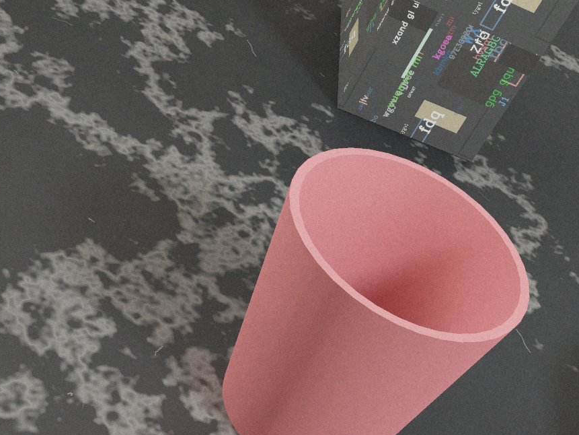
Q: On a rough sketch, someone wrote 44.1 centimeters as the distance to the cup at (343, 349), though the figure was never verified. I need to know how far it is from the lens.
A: ~34.1 centimeters.
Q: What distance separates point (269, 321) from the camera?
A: ~36 centimeters.
